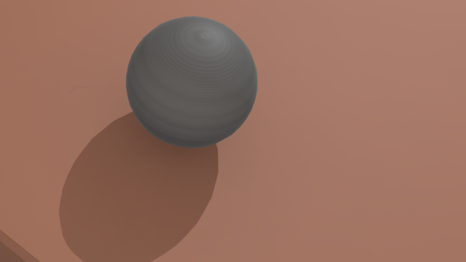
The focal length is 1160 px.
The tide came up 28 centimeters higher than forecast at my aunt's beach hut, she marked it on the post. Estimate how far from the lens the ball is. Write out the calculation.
Physical size ≈ 4.2 cm
Endpoints: (145, 128), (238, 35)
Size in the image = √((238 - 145)² + (128 - 35)²) = 132 px
Depth = focal length × physical size / size in the image = 1160 × 4.2 / 132 = 36.9 cm
